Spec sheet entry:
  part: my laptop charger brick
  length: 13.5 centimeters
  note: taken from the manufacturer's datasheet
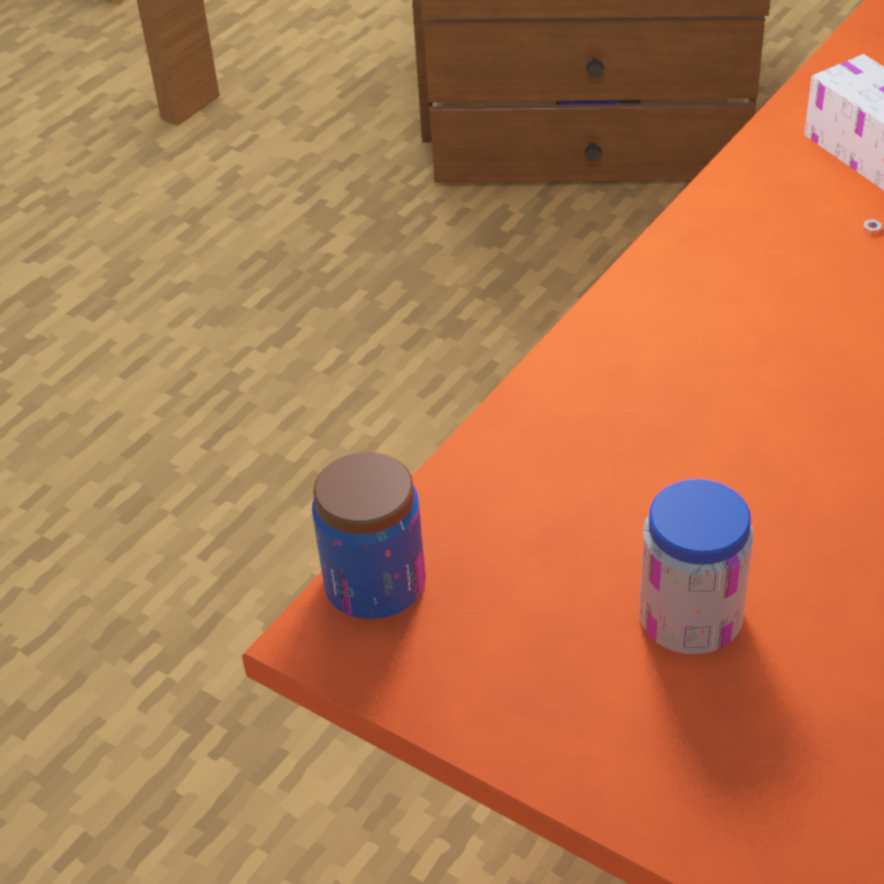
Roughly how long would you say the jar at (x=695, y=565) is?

13.3 centimeters

